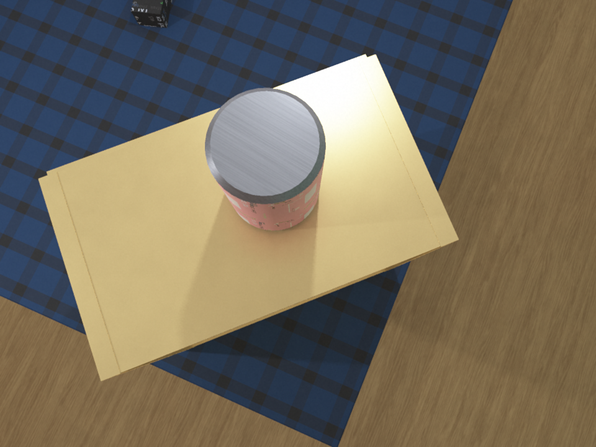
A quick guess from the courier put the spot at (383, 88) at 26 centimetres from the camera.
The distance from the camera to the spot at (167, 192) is 41 centimetres.
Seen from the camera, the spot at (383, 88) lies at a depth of 42 centimetres.
